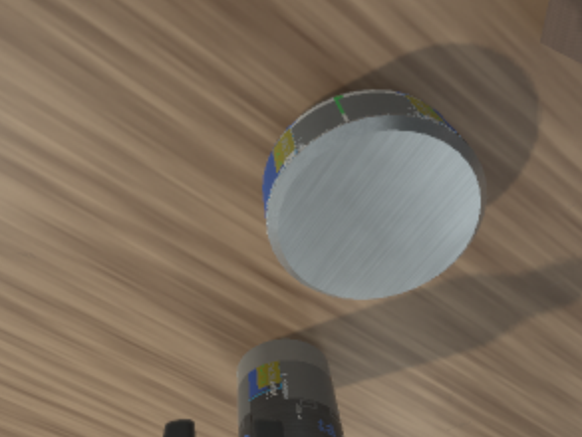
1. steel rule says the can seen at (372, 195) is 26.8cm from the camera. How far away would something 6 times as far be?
160.8cm
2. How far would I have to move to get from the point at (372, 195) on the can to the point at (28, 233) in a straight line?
about 20.9cm
